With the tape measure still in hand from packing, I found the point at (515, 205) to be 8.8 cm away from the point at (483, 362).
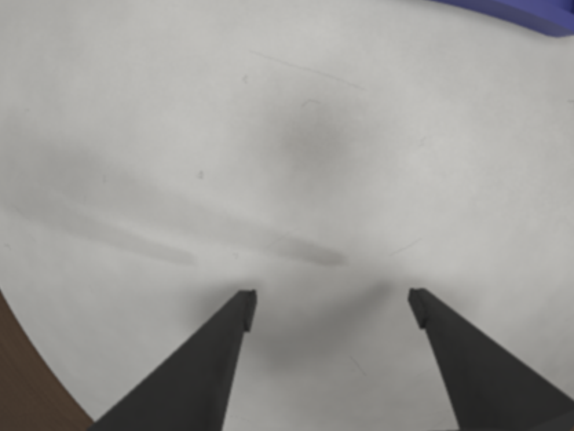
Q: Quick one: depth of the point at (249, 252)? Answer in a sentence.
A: The depth is 13.8 cm.
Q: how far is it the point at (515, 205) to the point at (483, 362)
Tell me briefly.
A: 8.8 cm
